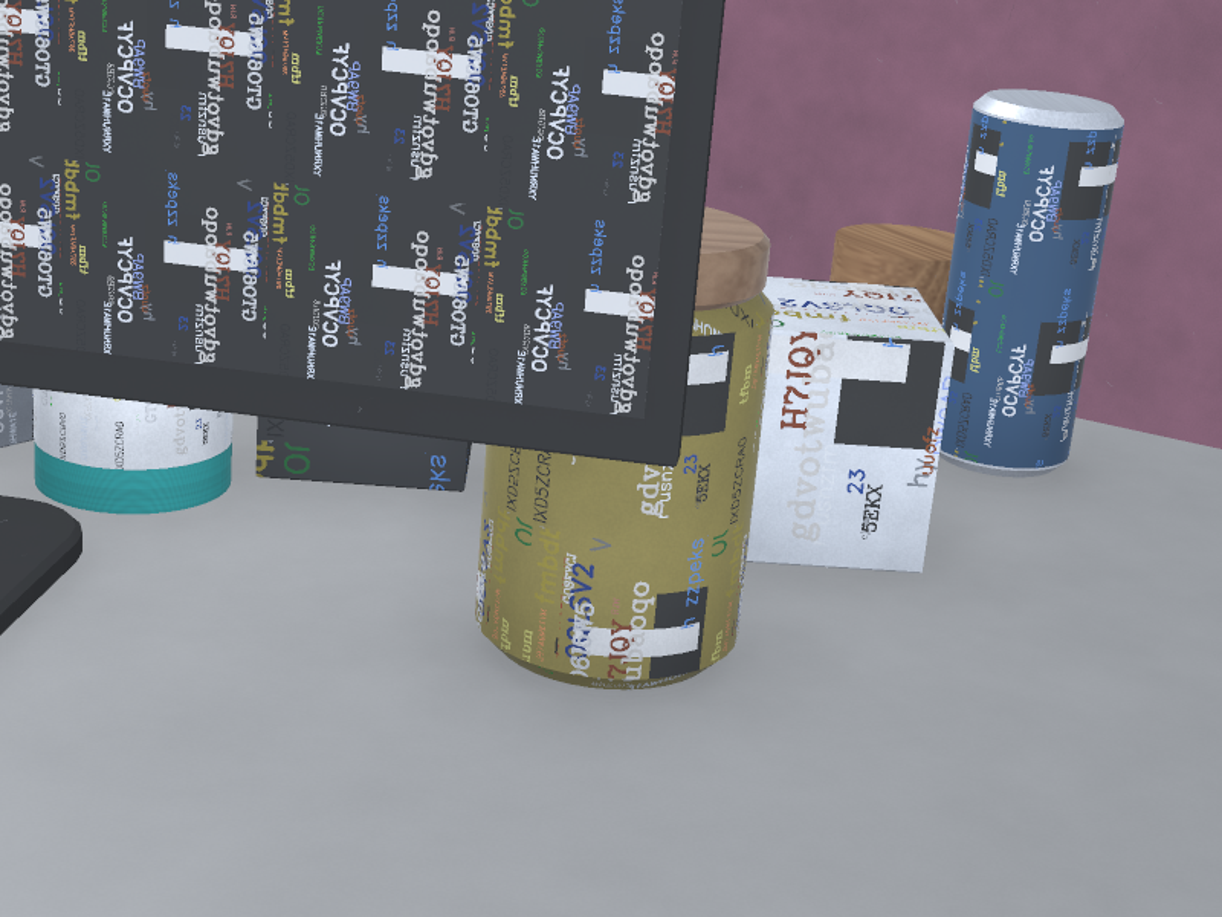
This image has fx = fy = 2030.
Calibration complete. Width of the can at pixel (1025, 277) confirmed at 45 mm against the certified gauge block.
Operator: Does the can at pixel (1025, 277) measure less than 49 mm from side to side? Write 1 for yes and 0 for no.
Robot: 1
